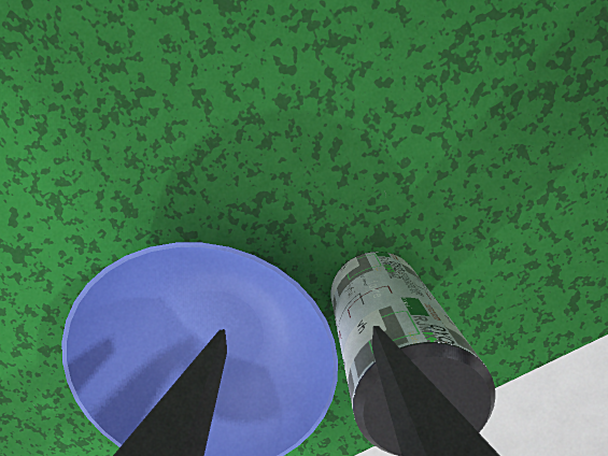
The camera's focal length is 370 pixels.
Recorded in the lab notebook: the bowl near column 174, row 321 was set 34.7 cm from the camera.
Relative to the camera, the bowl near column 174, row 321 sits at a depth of 34.7 cm.
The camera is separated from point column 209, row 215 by 32.3 cm.
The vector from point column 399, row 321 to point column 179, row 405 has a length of 13.3 cm.
